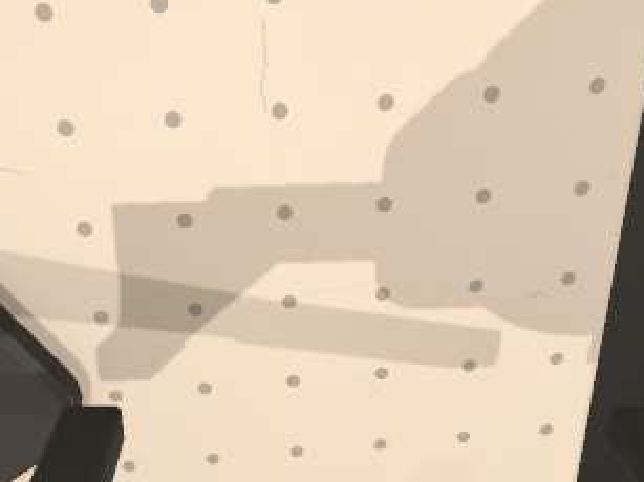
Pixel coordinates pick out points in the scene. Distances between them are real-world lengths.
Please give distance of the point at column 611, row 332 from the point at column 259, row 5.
1.043 m.
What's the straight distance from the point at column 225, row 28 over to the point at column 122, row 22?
0.015 m.
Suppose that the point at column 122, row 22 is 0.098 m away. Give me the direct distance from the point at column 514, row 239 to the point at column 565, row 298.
0.016 m.
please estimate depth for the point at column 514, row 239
0.12 m.
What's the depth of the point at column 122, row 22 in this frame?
0.098 m.
